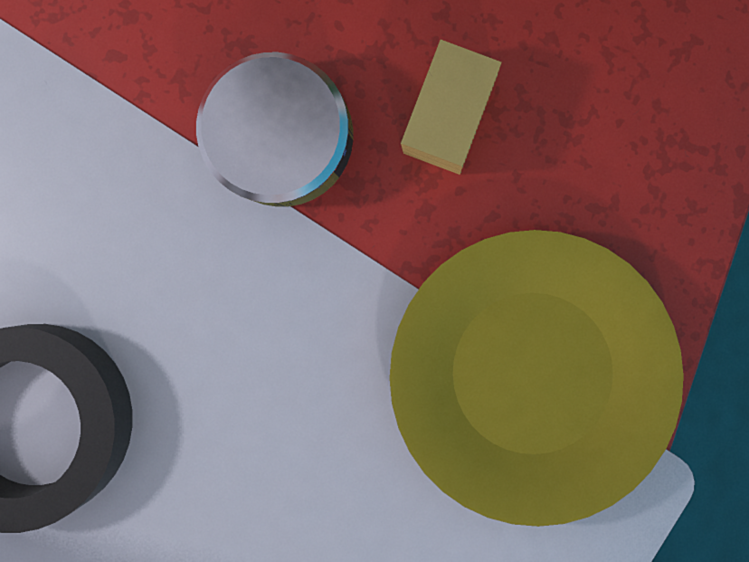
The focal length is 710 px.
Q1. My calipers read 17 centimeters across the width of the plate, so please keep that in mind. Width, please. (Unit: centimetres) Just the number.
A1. 17

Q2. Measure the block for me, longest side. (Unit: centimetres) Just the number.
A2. 6.7

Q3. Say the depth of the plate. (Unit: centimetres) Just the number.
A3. 42.9

